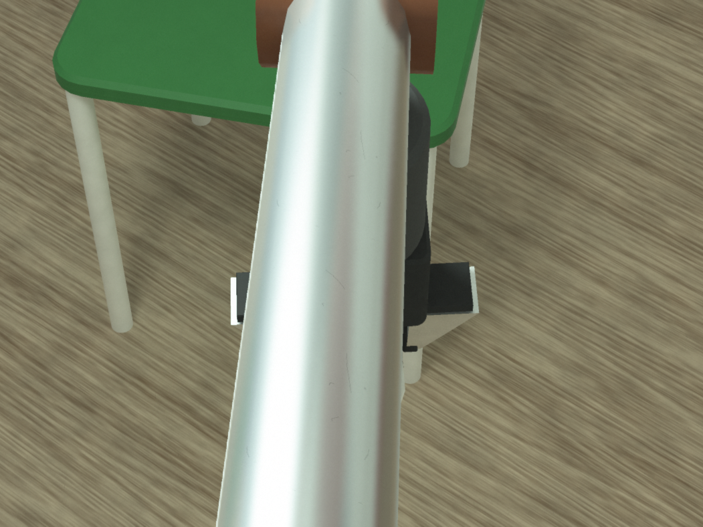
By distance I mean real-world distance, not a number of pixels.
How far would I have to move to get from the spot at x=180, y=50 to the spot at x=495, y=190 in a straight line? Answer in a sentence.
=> It's about 0.64 m.
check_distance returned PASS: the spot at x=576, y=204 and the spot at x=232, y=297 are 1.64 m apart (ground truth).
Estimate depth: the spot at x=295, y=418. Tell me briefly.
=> 0.37 m.
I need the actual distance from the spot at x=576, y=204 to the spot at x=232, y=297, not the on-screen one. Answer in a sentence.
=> I'll go with the given 1.64 m.
